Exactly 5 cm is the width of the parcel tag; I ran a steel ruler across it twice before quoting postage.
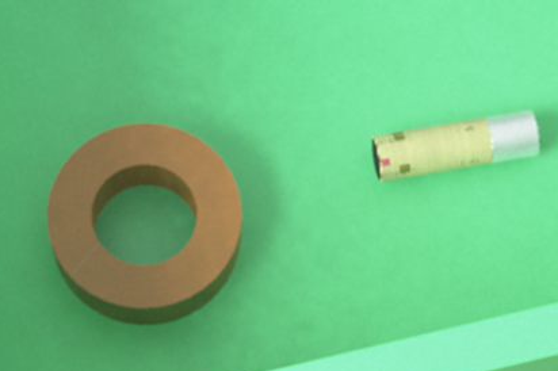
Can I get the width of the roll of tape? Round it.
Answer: about 6 cm
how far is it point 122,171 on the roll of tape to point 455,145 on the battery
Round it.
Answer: about 10 cm
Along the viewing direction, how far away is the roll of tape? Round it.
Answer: about 62 cm
